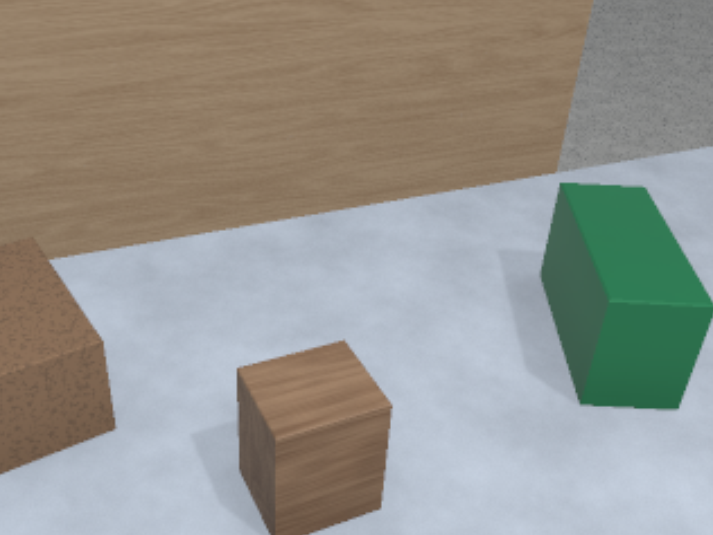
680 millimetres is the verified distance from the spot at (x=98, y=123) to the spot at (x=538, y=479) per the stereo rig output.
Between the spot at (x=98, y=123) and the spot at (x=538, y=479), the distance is 680 millimetres.
